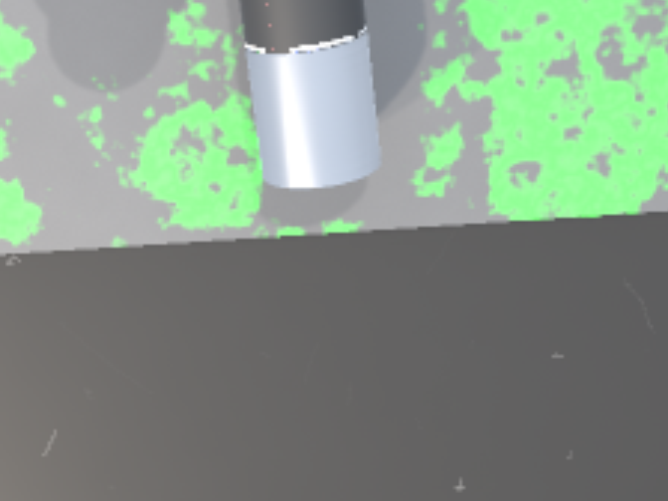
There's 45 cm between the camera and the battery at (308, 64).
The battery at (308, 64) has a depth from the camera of 45 cm.
